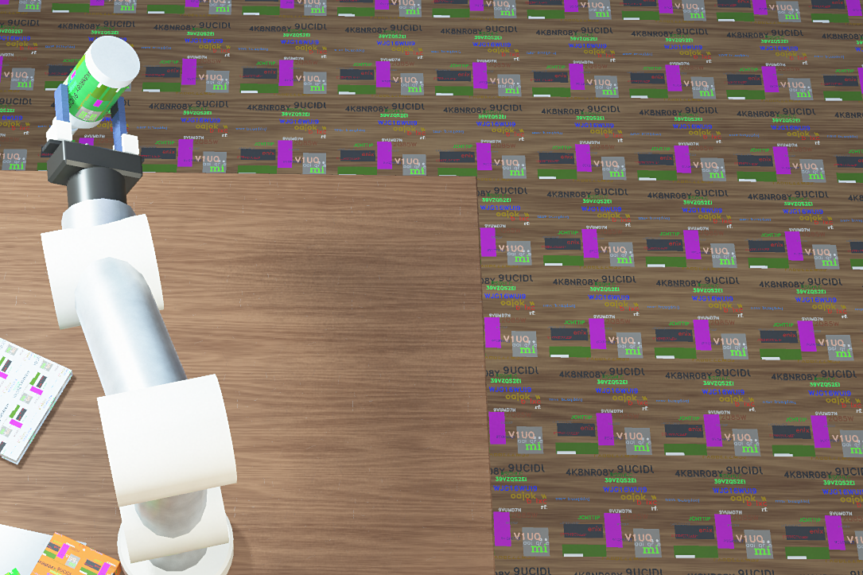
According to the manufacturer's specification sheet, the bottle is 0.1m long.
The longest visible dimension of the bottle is 0.1m.
